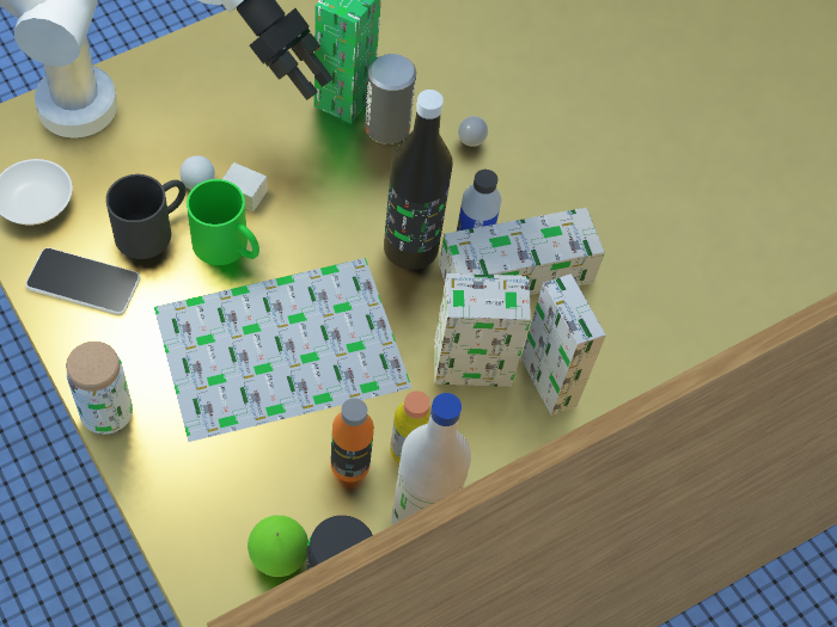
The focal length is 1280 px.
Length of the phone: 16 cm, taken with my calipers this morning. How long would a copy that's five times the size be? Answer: 80 cm
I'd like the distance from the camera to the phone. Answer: 194 cm
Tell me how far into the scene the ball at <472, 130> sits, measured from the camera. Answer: 202 cm
